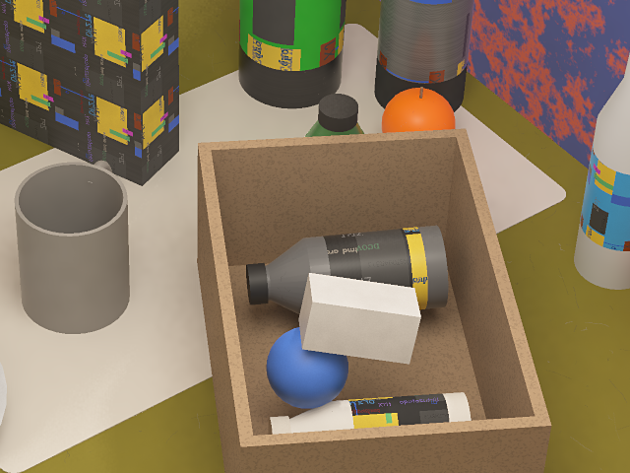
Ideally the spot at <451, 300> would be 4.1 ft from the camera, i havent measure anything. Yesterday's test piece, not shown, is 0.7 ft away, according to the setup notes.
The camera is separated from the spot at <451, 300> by 5.3 ft.
